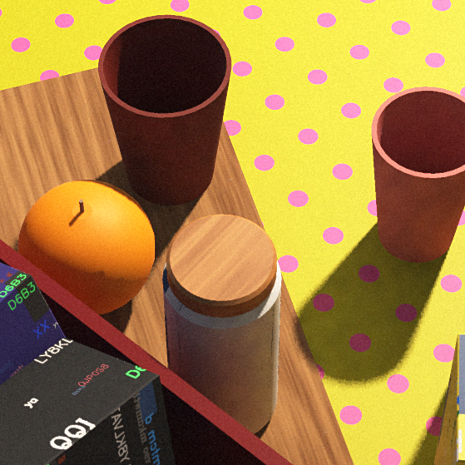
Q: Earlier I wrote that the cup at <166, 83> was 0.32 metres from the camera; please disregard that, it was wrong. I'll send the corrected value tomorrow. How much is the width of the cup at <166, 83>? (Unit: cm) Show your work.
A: Depth ≈ 111.2 cm
Edge pixels: (104, 98), (222, 119)
Apparent size = √((222 - 104)² + (119 - 98)²) = 120 px
Focal length ≈ 1870 px
Actual size = depth × apparent size / focal length = 111.2 × 120 / 1870 = 7.1 cm
